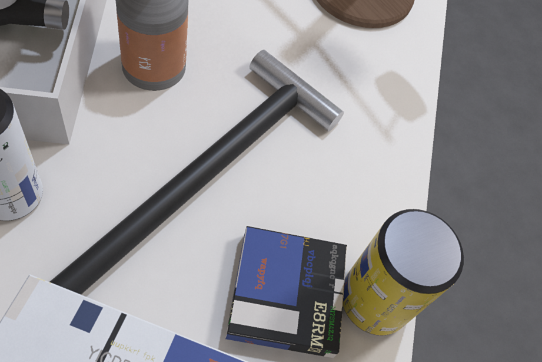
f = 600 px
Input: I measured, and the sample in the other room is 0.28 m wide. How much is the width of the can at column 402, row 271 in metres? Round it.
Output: 0.06 m.
